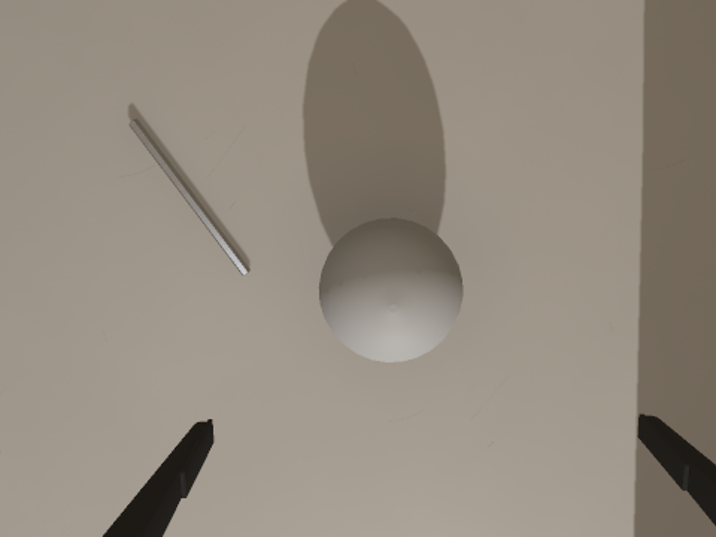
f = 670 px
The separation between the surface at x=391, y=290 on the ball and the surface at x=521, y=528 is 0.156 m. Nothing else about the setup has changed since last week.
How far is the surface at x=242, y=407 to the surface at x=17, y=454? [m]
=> Straight line: 0.106 m.
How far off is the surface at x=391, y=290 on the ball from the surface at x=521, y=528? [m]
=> I get 0.156 m.
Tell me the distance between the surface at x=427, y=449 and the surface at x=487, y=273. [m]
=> Straight line: 0.087 m.
